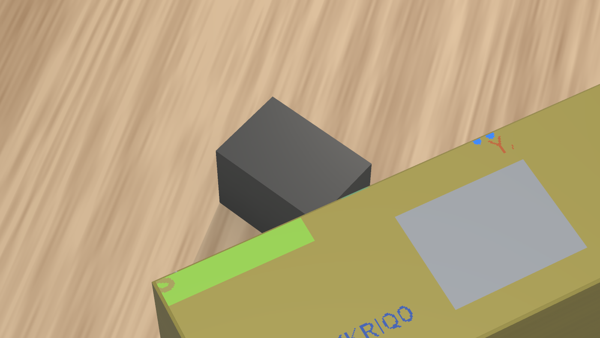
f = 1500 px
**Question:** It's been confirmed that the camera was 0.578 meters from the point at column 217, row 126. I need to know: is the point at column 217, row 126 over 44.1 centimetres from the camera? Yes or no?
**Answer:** yes

